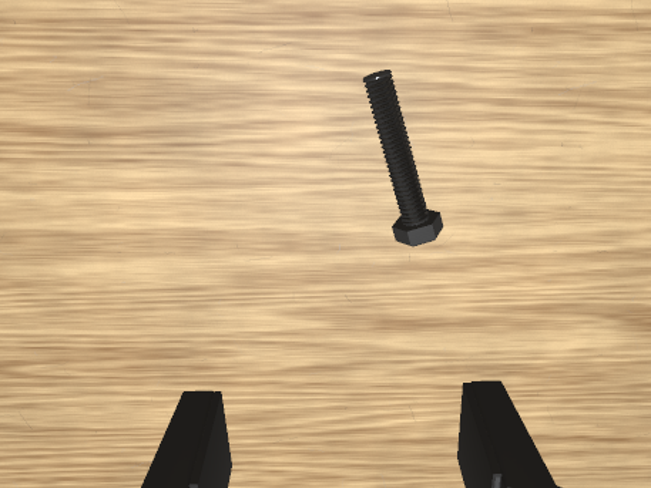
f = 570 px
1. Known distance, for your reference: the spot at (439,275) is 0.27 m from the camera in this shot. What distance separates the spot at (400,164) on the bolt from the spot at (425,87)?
0.034 m
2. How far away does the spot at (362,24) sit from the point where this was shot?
0.223 m
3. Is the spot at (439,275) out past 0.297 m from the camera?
No
